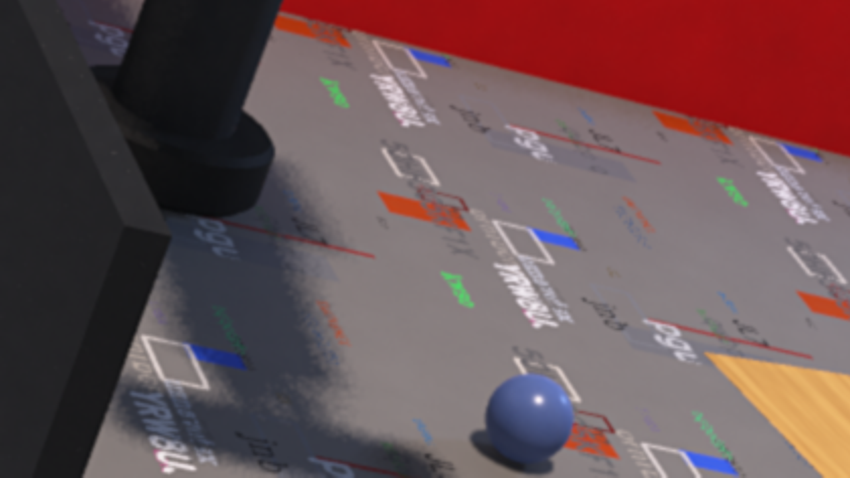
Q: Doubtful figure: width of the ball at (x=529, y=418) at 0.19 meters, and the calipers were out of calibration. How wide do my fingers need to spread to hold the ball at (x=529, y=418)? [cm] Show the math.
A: Depth ≈ 188.3 cm
Opposite edges: (485, 425), (571, 411)
Size in pixels = √((571 − 485)² + (425 − 411)²) = 87 px
Focal length ≈ 3940 px
Real size = depth × size in pixels ÷ focal length = 188.3 × 87 ÷ 3940 = 4.2 cm
